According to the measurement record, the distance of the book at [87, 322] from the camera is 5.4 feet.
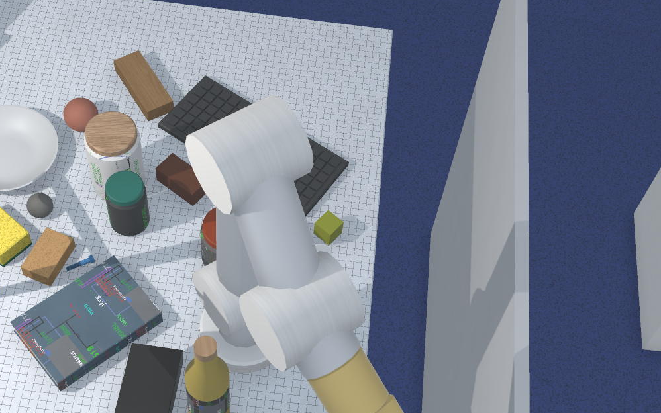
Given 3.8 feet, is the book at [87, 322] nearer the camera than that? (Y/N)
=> N
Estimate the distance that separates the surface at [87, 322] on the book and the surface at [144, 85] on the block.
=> 1.5 feet
